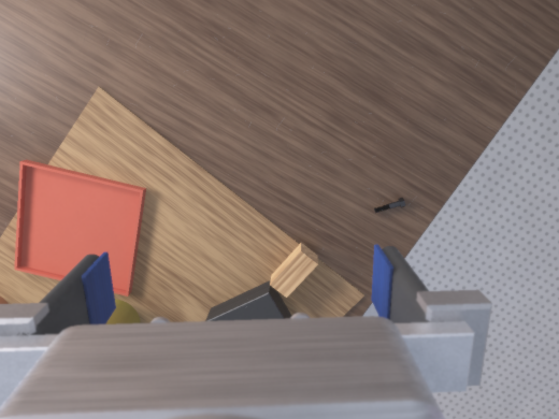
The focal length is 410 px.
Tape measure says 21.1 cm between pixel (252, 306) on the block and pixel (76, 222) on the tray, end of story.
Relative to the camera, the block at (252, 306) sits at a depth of 43.8 cm.
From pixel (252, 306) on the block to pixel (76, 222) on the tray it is 21.1 cm.
